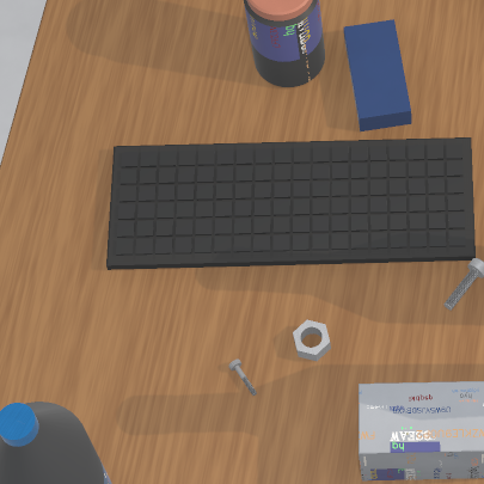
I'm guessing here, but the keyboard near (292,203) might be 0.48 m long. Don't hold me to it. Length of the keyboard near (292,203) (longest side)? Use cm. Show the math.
Distance from the camera ~ 192.7 cm
Edge pixels: (110, 208), (472, 198)
Apparent size = sqrt((472 - 110)**2 + (208 - 198)**2) = 362 px
Focal length ~ 1960 px
Actual size = distance from the camera * apparent size / focal length = 192.7 * 362 / 1960 = 35.6 cm
